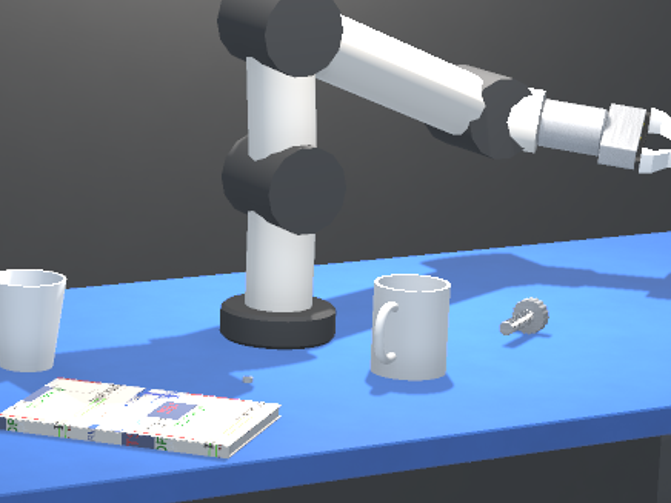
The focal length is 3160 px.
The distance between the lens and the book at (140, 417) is 9.8 feet.
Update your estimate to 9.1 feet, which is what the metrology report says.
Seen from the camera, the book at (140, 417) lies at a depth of 9.1 feet.
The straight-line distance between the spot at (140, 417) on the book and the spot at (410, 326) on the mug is 1.1 feet.
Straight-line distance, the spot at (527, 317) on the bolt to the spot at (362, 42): 1.1 feet.
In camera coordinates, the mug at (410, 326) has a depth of 9.8 feet.
